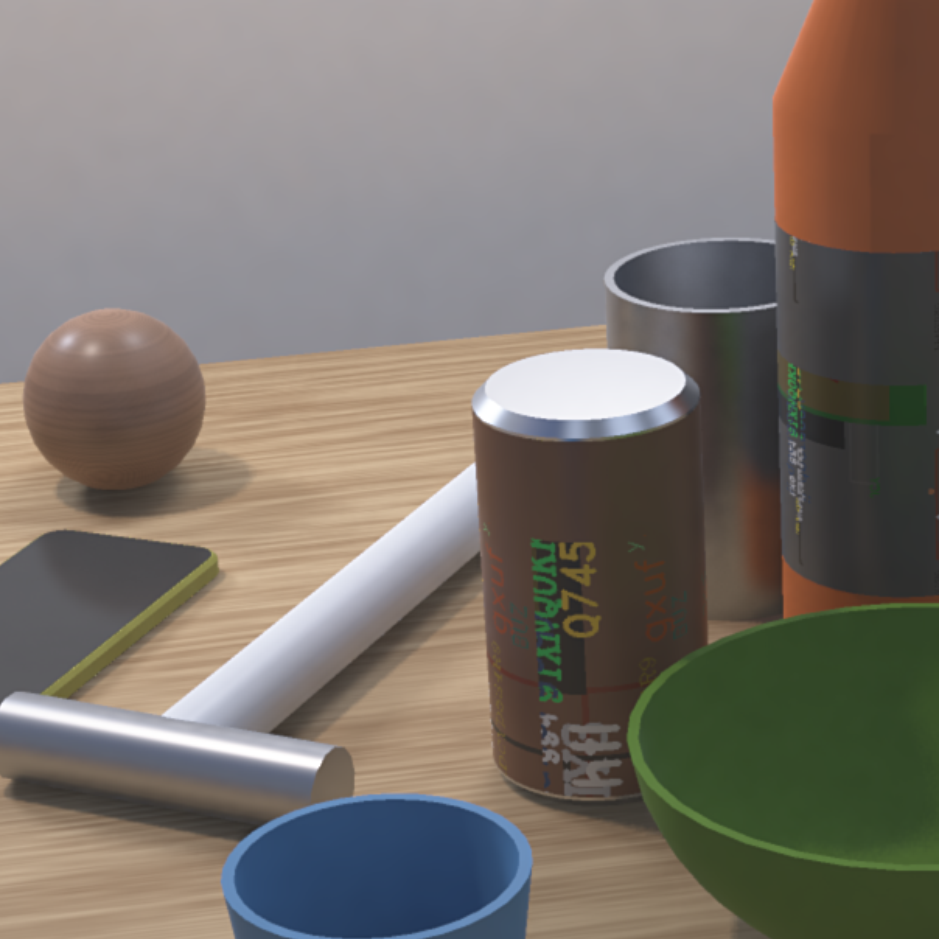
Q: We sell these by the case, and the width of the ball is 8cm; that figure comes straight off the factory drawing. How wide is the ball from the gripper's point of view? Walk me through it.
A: Actual span: about 8.0 cm (given)
No estimate is needed, so the answer is 8.0 cm.
